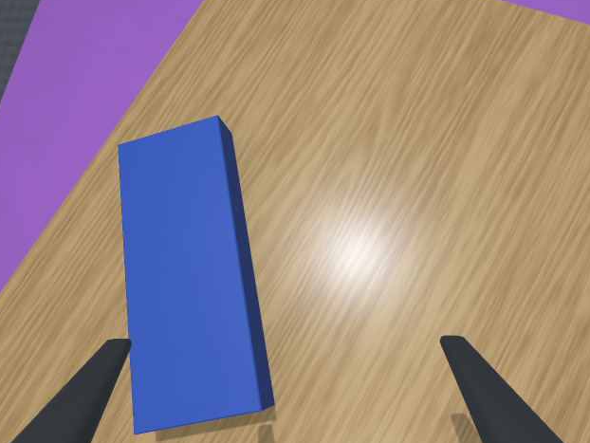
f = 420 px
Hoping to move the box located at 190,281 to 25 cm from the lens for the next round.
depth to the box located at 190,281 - 25.3 cm
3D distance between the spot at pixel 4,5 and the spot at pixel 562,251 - 210 cm
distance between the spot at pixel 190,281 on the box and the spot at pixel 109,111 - 17.7 cm
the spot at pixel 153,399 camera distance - 23.8 cm
